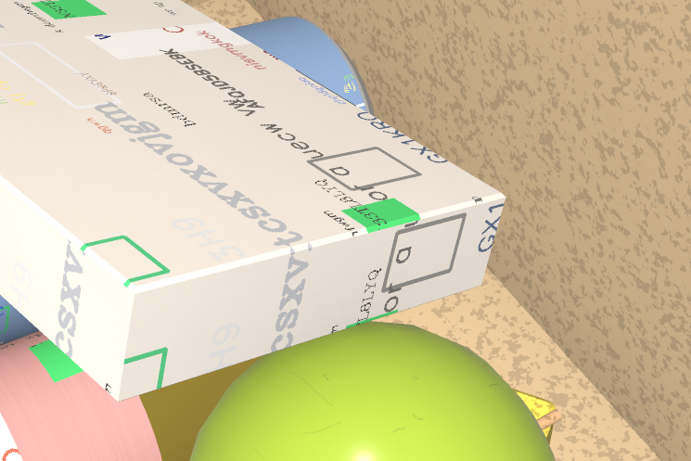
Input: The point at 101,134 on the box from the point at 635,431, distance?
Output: 8.7 in
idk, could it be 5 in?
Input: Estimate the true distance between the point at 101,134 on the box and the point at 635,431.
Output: 8.7 in
